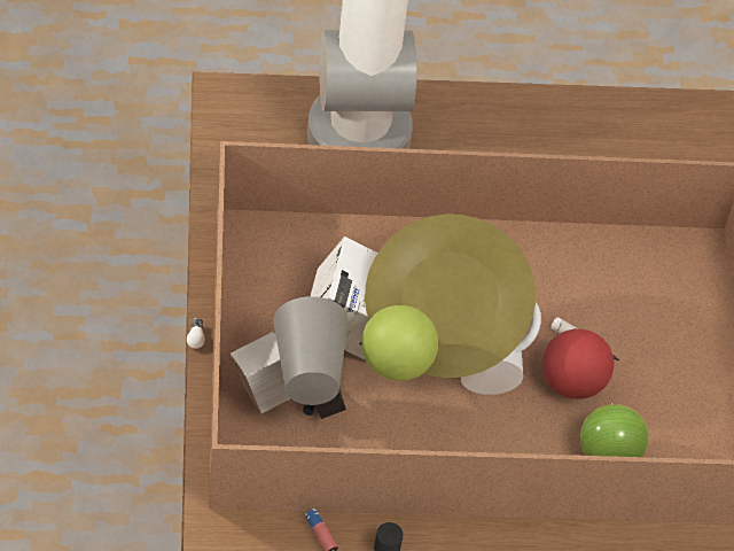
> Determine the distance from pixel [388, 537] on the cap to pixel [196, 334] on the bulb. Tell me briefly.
approx 33cm
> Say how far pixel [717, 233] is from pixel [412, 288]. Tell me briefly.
approx 42cm
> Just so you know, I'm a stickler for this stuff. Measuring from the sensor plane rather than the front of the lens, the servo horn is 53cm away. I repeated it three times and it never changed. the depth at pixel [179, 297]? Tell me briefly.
About 336cm from the camera.
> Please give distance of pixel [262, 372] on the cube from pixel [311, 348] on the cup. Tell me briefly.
I get 9cm.
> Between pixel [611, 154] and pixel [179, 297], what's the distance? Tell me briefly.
~91cm
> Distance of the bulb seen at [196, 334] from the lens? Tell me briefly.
245cm from the camera.
